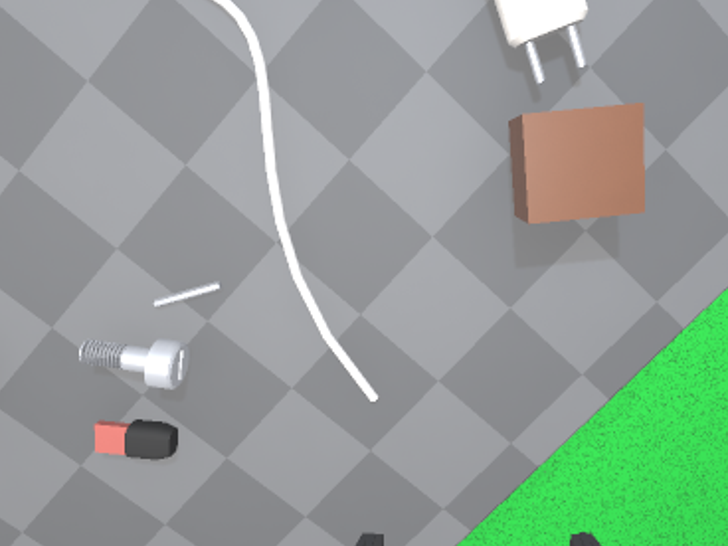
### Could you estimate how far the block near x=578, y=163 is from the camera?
~20.8 cm.

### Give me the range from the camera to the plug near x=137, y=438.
~28.2 cm.

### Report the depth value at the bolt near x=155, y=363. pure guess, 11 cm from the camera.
~26.2 cm.

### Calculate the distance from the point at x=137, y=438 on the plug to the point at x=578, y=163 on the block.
~24.4 cm.

